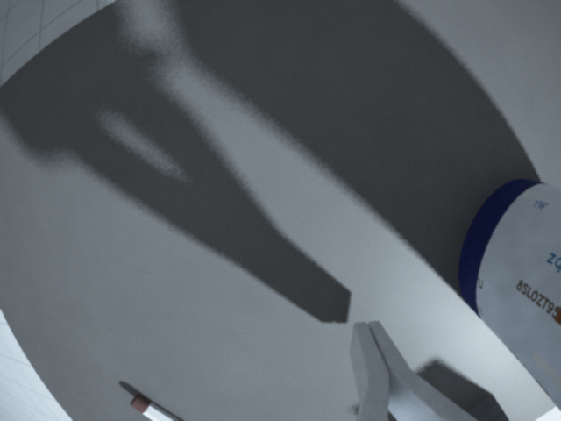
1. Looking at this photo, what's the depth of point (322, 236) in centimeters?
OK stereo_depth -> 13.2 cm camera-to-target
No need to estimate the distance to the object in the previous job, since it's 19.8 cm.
13.2
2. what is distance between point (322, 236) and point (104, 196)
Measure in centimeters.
12.3
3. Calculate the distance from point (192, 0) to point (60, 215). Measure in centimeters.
15.4
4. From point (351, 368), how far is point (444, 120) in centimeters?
15.5
